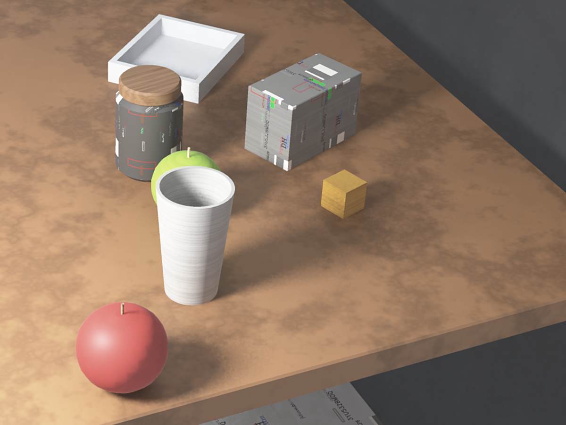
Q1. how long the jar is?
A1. 0.4 ft

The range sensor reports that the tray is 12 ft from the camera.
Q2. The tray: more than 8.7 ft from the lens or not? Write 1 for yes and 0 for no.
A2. 1

